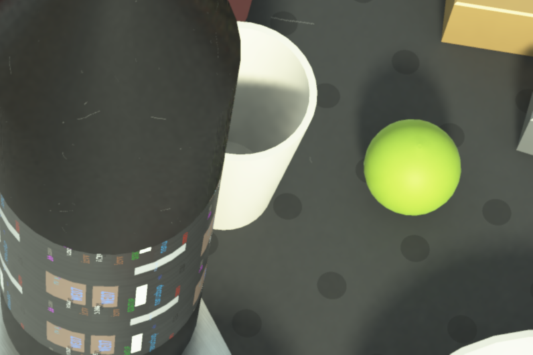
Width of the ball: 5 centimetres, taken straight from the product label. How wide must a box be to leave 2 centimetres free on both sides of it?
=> 9 centimetres
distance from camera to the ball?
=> 105 centimetres
